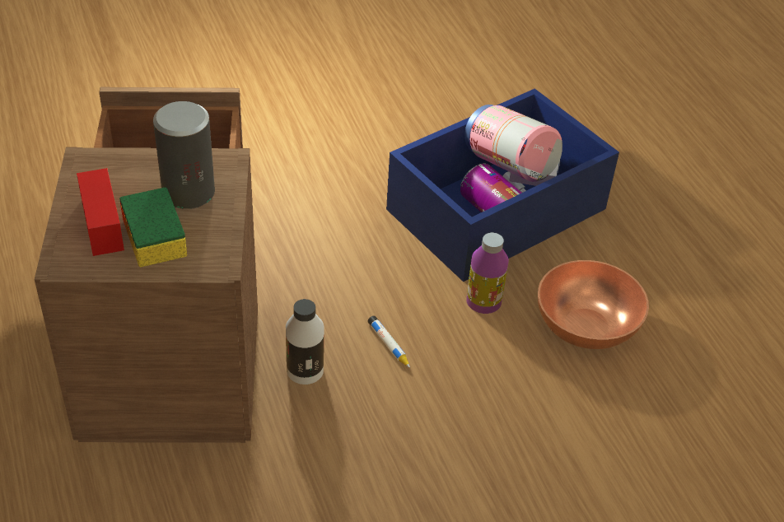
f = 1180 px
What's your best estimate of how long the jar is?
roughly 16cm
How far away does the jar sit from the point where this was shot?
roughly 180cm
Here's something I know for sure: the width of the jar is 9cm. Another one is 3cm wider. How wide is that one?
12cm
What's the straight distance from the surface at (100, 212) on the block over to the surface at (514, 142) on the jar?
roughly 73cm
